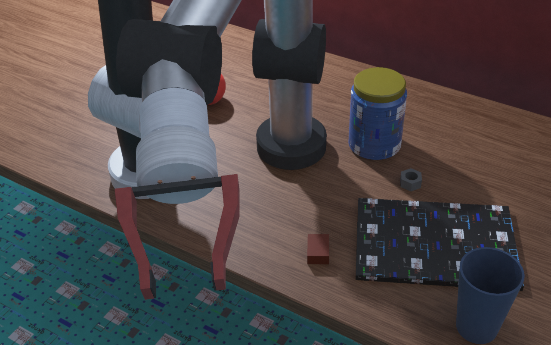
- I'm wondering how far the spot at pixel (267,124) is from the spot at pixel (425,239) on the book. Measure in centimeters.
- 34.1 cm
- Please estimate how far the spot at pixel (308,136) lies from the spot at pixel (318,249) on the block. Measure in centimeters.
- 23 cm
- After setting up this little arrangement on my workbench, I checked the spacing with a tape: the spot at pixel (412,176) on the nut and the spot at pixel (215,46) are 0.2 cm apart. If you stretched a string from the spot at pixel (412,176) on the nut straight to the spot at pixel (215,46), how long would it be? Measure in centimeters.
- About 45.9 cm, going by the photo. Is 0.2 cm a typo?
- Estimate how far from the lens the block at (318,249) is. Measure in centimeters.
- 101.8 cm
